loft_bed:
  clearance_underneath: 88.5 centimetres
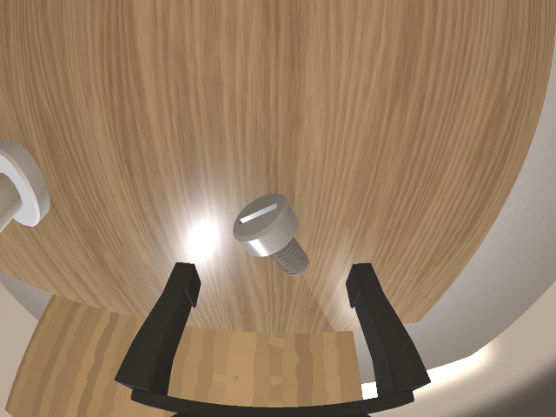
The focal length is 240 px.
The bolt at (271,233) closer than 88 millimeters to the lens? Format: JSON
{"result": false}
